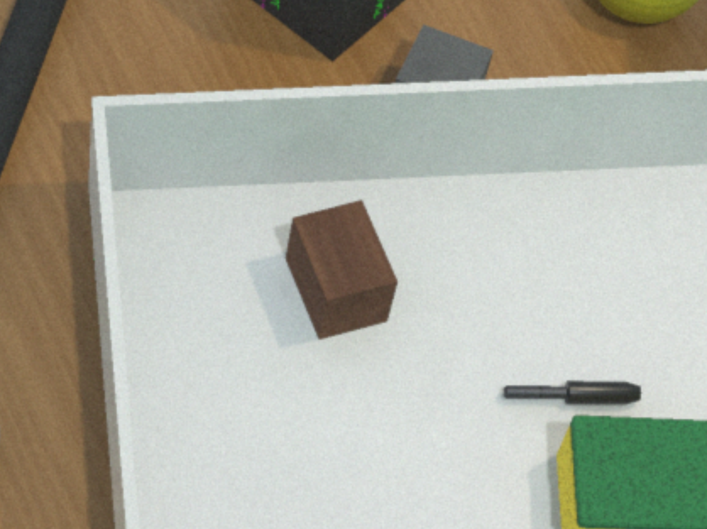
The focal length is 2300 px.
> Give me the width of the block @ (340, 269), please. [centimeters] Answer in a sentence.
Edge to edge, the block @ (340, 269) spans 4.6 cm.
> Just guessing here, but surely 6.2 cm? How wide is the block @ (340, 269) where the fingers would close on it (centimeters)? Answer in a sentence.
The block @ (340, 269) measures 4.6 cm across.
